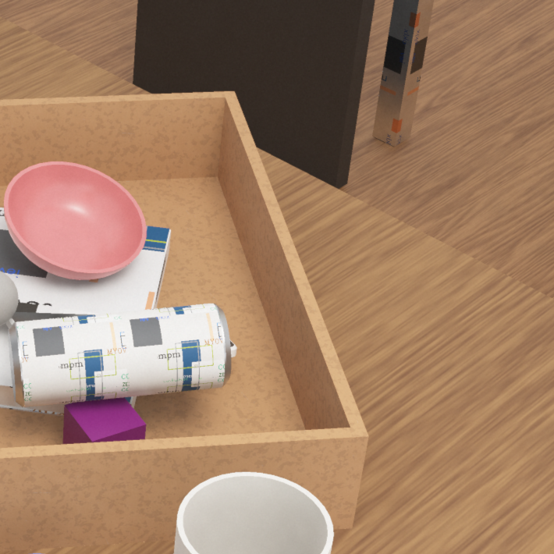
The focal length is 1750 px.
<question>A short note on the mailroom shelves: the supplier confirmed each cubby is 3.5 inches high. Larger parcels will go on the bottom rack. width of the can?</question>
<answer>Approx. 2 inches</answer>
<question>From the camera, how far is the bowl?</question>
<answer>Approx. 49.8 inches</answer>
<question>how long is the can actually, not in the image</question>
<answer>Approx. 5.3 inches</answer>
